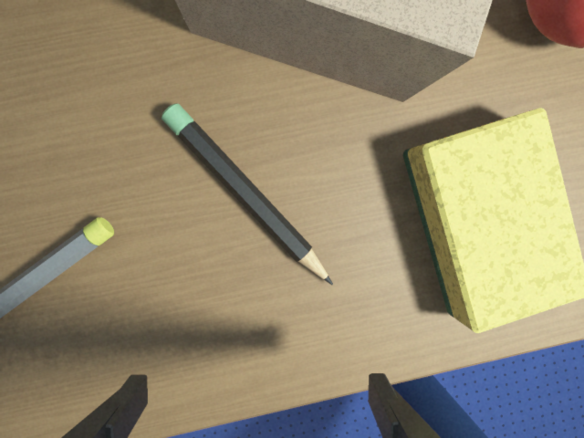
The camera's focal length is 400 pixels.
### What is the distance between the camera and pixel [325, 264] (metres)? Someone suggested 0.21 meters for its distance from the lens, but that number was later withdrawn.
About 0.201 meters.

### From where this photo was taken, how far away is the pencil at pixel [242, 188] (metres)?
I'd say 0.185 meters.

